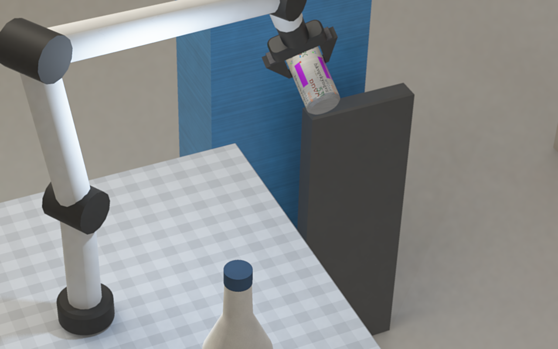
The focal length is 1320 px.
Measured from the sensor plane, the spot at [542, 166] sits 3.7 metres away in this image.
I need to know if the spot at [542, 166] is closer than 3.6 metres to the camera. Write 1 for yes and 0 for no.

0

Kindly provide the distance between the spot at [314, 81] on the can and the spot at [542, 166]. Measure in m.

approx. 1.8 metres

